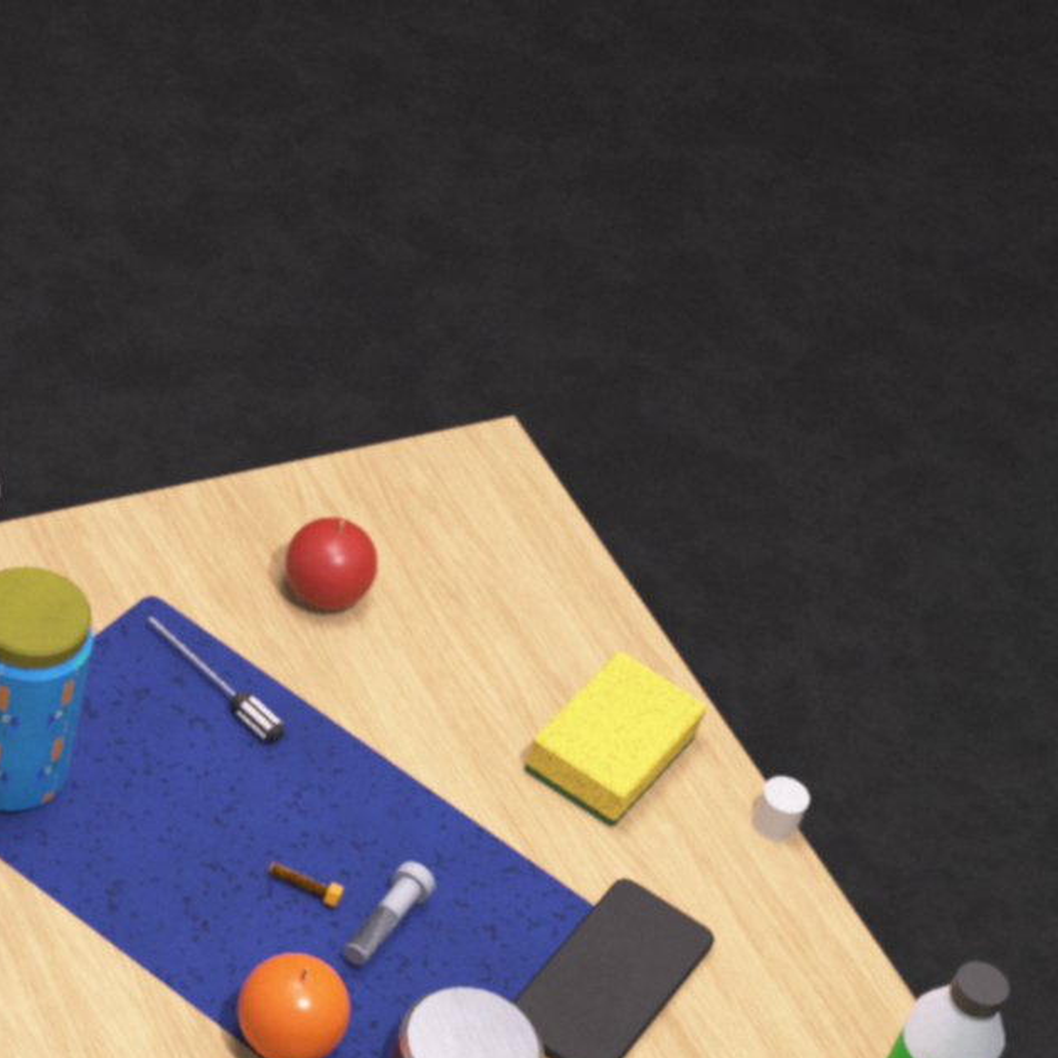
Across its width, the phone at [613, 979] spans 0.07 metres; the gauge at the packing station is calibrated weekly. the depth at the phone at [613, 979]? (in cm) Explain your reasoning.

Actual size = 7.0 cm (as stated)
Edge pixels: (564, 942), (656, 1016)
Size in the image = √((656 - 564)² + (1016 - 942)²) = 118 px
Focal length ≈ 3210 px
Depth = focal length × actual size / size in the image = 3210 × 7.0 / 118 = 190.4 cm
